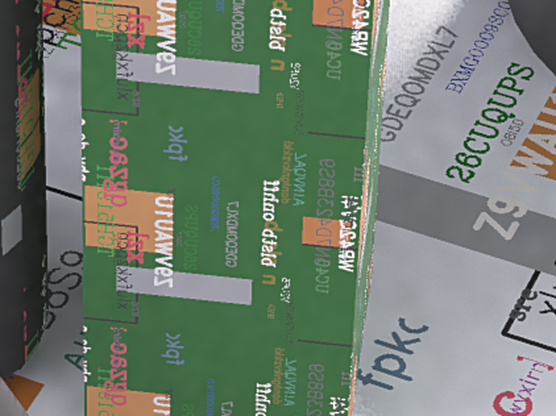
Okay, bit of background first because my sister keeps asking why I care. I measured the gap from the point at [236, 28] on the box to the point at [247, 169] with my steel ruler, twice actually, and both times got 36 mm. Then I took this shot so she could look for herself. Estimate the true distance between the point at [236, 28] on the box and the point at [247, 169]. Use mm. 36 mm.
